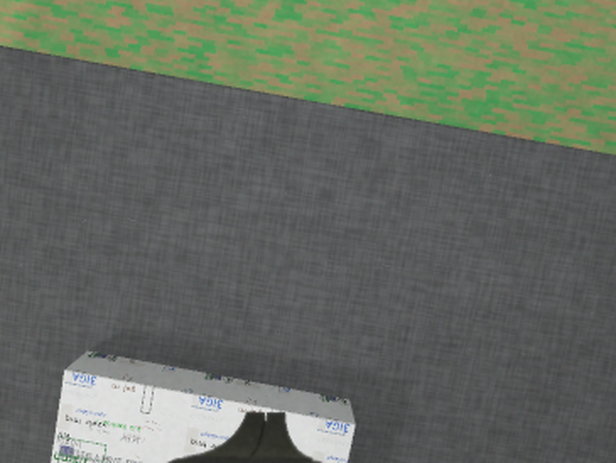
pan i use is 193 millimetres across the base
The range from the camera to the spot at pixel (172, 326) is 447 millimetres.
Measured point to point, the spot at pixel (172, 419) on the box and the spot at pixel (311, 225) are 202 millimetres apart.
